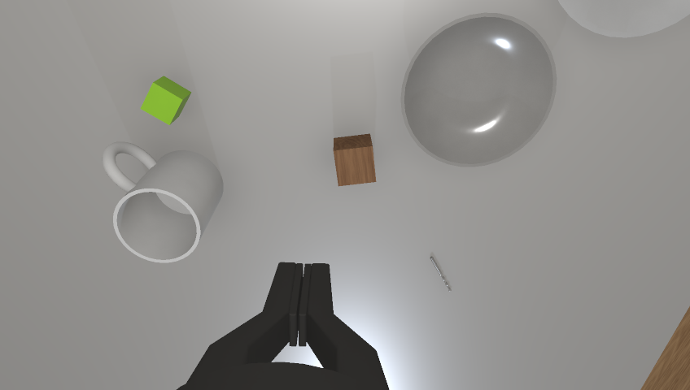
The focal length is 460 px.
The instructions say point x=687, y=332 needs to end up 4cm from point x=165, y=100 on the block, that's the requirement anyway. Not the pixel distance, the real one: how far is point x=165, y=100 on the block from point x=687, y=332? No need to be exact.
182cm.
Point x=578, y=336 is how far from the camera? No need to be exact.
55cm.
